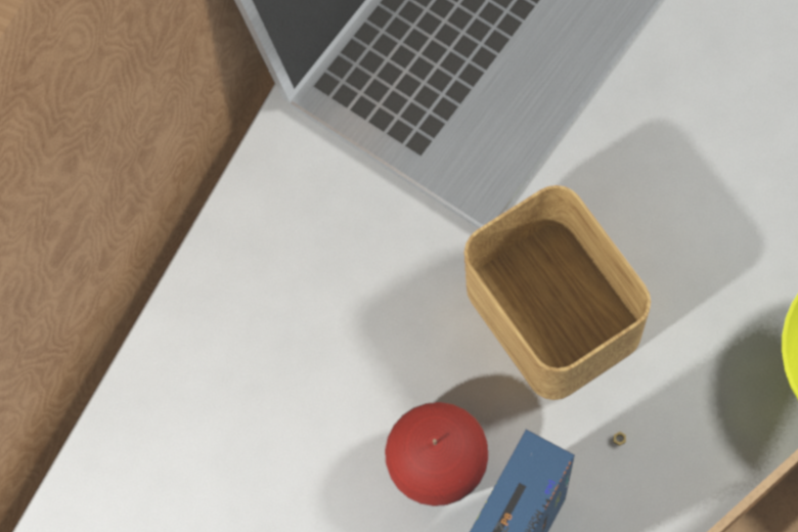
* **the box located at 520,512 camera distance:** 111 cm
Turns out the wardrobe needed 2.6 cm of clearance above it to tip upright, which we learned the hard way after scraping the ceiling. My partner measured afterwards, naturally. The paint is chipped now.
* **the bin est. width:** 12 cm
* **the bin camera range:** 133 cm
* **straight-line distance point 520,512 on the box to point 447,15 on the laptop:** 48 cm
